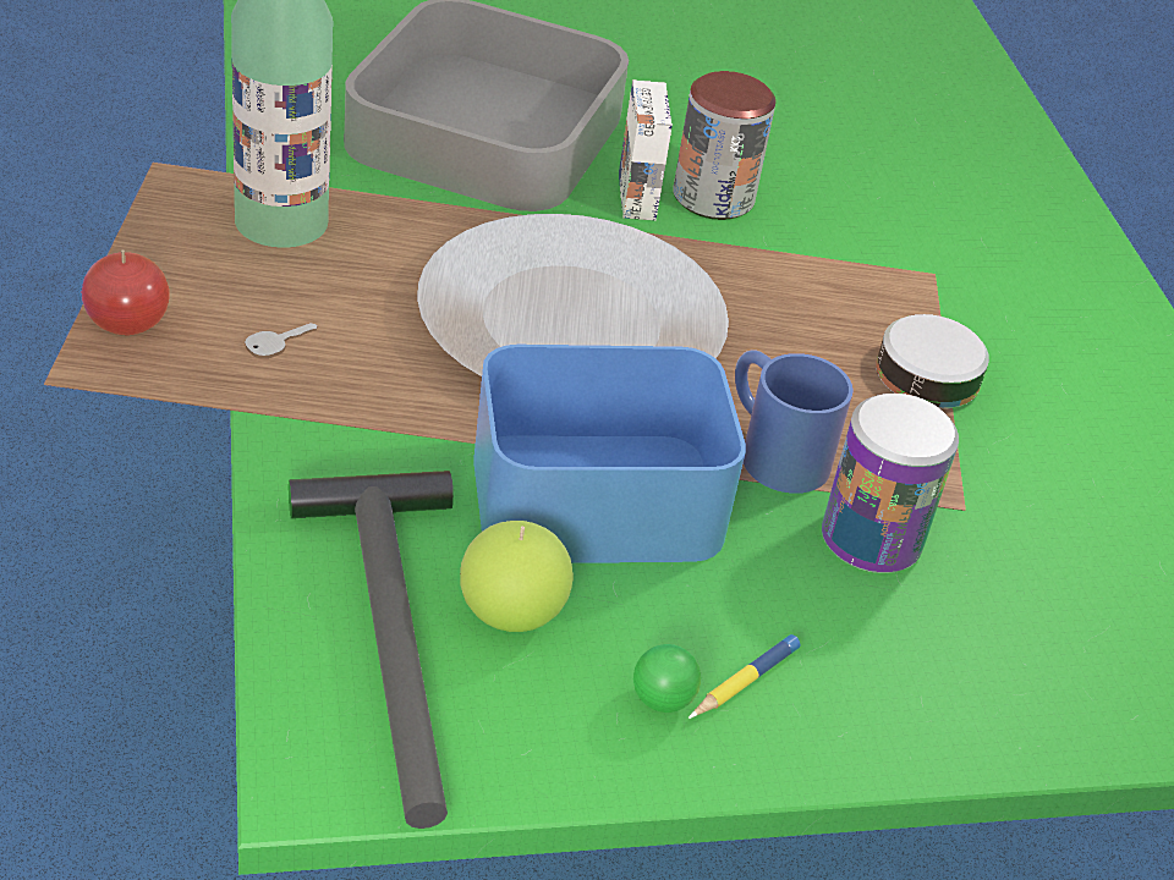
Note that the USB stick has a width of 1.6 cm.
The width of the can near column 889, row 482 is 7.2 cm.
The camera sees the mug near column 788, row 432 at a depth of 126.3 cm.
